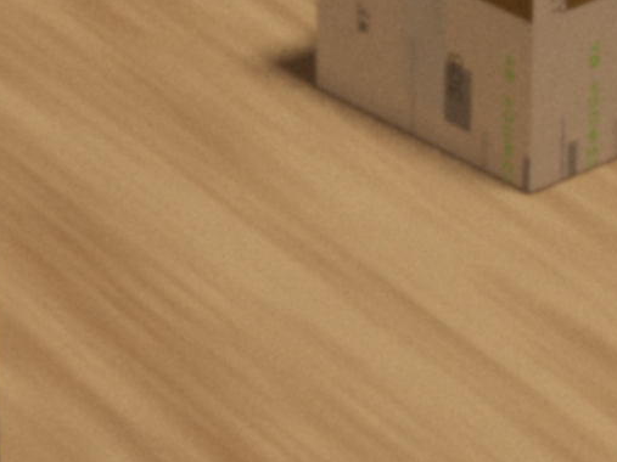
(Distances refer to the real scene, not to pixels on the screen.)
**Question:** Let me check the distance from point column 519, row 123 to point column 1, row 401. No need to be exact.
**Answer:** 5 inches

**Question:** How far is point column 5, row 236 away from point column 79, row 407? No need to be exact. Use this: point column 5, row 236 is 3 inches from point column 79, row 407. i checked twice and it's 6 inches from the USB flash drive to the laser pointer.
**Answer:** 3 inches

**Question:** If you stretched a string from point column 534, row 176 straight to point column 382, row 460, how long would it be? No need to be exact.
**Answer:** 5 inches

